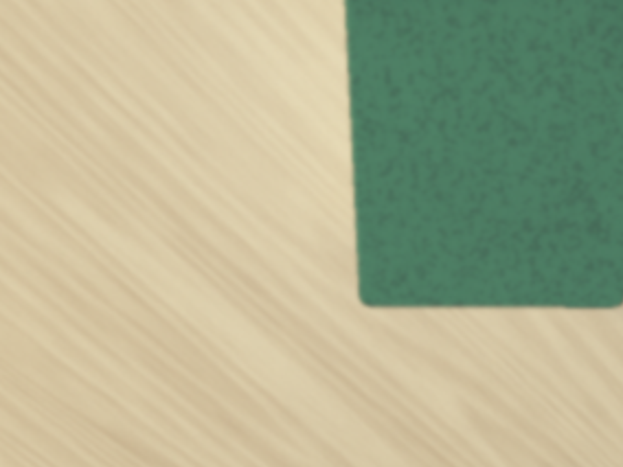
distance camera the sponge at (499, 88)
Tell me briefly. The sponge at (499, 88) sits about 17.9 cm away.
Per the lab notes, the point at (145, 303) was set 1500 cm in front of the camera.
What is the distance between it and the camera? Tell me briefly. Roughly 25.6 cm. The 1500 cm figure must have the wrong number or unit.
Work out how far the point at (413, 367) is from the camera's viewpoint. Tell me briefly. 25.5 cm or so.
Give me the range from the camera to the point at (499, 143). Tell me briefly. About 18.4 cm.
